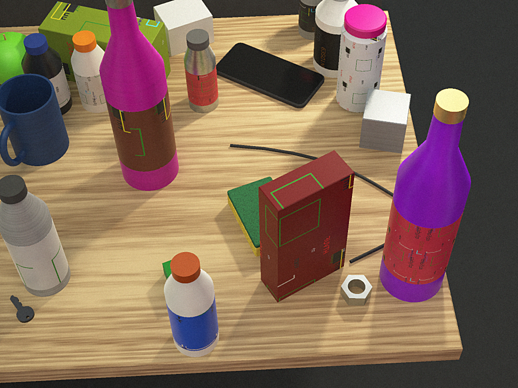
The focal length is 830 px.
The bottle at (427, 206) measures 7.3 cm across.
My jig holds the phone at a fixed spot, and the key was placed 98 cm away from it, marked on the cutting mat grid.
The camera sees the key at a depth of 98 cm.
